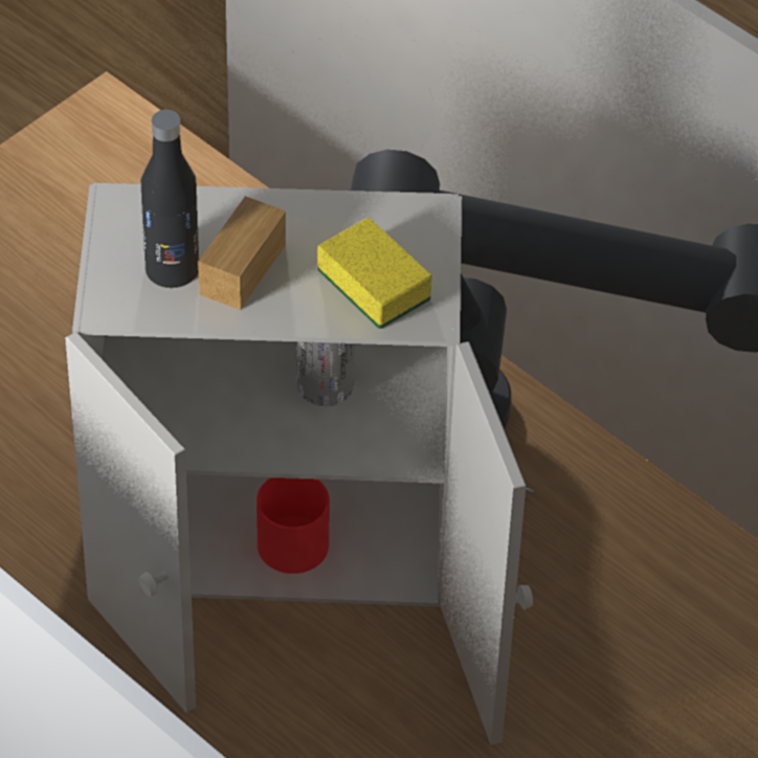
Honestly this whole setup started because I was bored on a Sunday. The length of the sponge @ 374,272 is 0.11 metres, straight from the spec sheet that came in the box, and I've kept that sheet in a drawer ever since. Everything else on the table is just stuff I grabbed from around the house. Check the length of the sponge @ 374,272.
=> 0.11 metres
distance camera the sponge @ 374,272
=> roughly 3.14 metres
